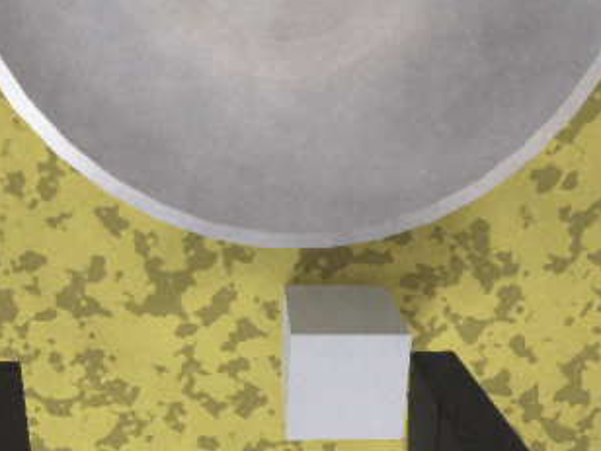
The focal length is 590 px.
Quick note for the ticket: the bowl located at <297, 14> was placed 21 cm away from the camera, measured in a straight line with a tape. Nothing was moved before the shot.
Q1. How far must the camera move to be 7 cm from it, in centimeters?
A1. 14 cm

